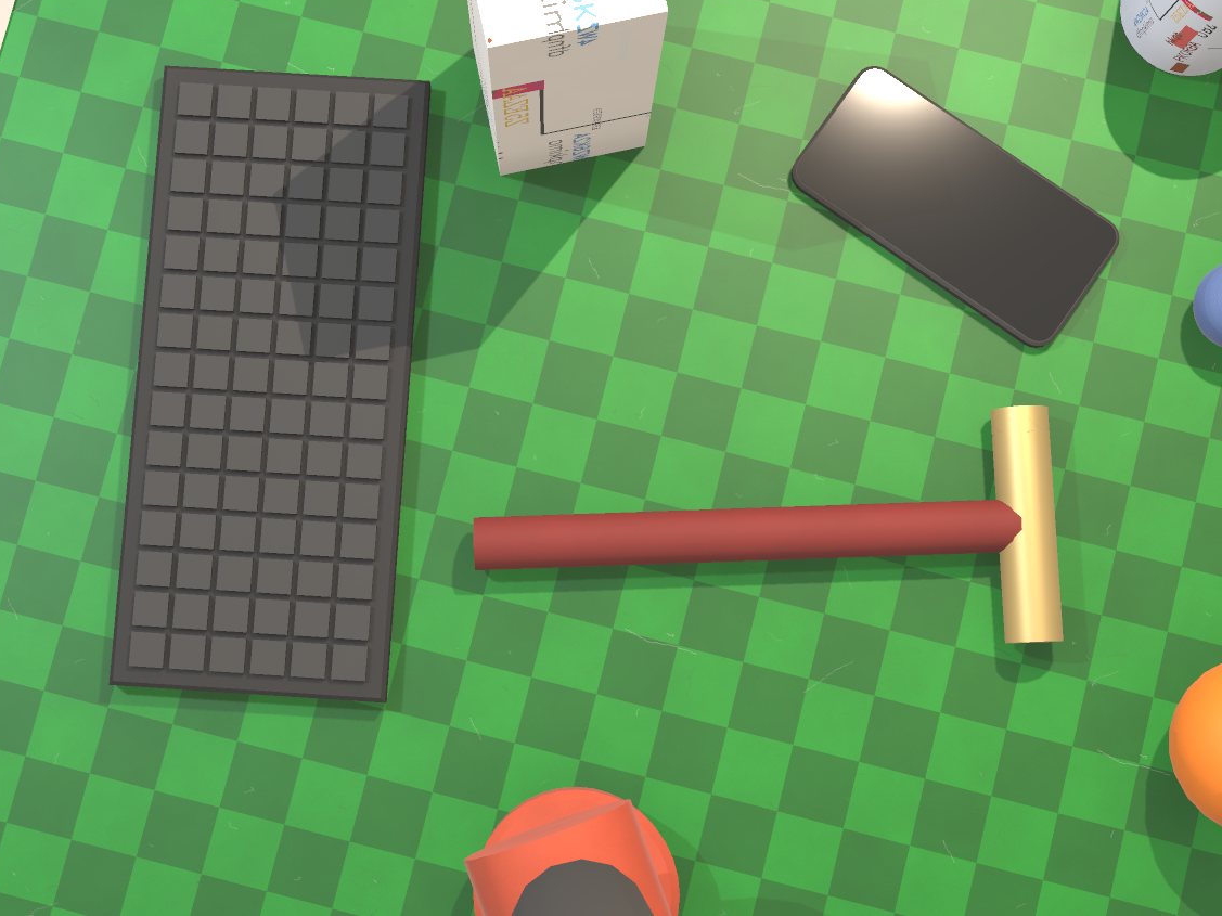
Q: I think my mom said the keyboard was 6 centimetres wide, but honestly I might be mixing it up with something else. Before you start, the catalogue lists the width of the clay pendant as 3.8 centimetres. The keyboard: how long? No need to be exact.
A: Around 30 centimetres.
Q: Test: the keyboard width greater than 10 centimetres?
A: Yep.
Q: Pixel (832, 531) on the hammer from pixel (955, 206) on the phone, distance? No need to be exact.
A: Around 17 centimetres.
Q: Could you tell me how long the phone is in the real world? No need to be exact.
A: Around 15 centimetres.
